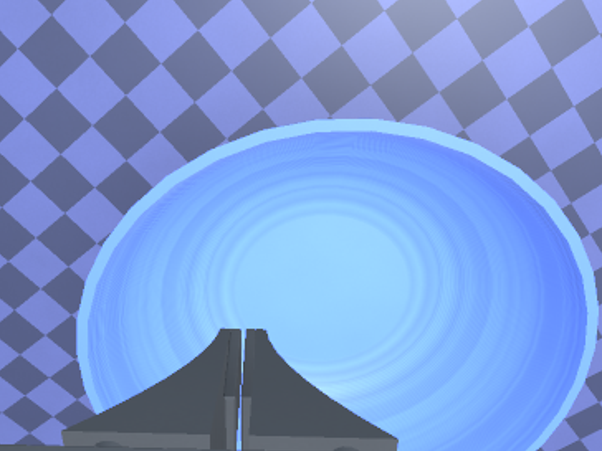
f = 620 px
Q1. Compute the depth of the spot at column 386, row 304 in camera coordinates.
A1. 22.5cm.

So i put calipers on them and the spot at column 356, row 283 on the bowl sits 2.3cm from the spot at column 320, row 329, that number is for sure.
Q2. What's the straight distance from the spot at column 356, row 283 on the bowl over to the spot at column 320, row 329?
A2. 2.3cm.

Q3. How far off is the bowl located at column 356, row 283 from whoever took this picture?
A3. 21.6cm.

